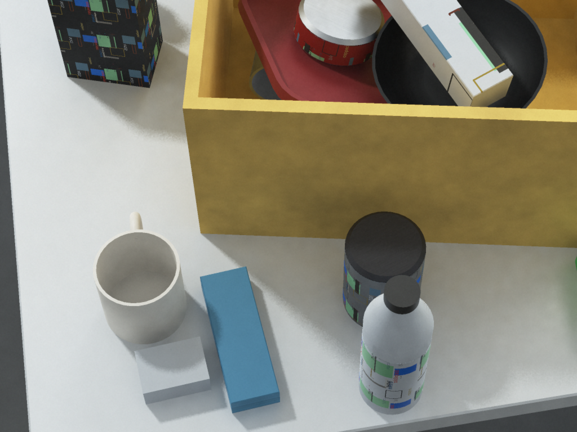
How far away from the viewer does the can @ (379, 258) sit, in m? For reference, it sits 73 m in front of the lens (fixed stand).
It looks closer to 1.234 m, so I'd double-check that 73 m.
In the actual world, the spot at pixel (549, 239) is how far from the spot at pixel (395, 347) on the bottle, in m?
0.272 m.
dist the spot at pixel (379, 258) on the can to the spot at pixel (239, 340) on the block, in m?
0.16 m.
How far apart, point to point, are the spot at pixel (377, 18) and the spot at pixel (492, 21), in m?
0.111 m.
